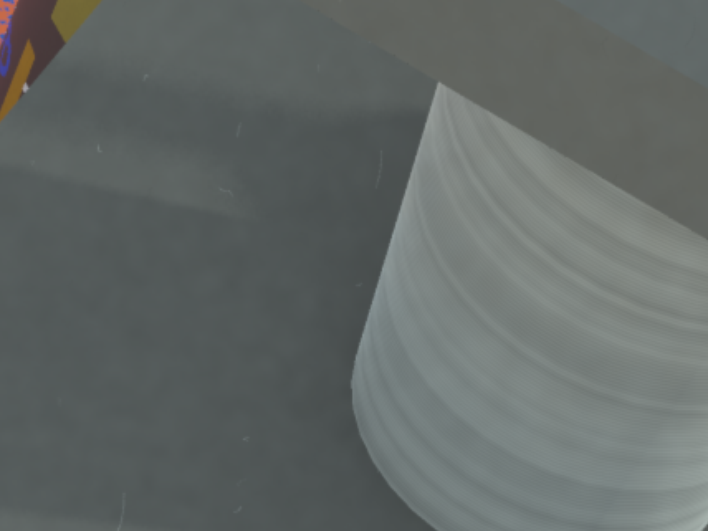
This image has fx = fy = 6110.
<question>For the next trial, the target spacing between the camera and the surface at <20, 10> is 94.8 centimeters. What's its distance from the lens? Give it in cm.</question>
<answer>102.2 centimetres</answer>
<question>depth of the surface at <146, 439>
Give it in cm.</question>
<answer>78.2 centimetres</answer>
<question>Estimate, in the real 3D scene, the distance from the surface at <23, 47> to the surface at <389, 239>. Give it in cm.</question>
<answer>21 centimetres</answer>
